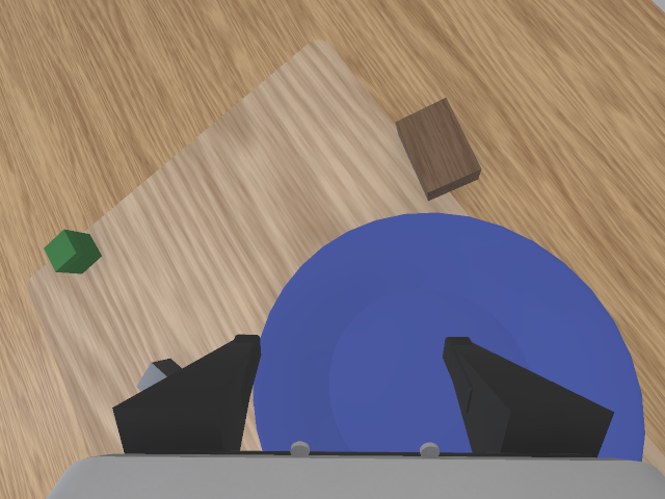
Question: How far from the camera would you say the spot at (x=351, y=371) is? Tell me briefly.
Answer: Somewhere near 276 millimeters.

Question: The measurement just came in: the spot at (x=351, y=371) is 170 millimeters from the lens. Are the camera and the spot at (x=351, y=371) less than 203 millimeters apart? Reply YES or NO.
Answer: YES

